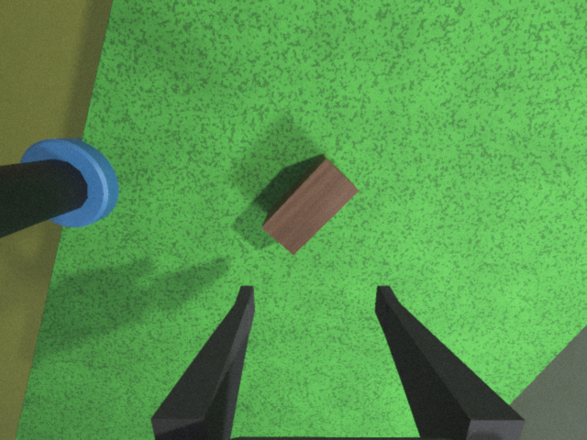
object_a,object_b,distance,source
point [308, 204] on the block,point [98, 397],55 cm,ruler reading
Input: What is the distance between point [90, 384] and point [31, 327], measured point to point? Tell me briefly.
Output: Going straight from point [90, 384] to point [31, 327] covers 165.8 cm.
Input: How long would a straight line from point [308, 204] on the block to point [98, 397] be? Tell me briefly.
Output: Between point [308, 204] on the block and point [98, 397], the distance is 55 cm.
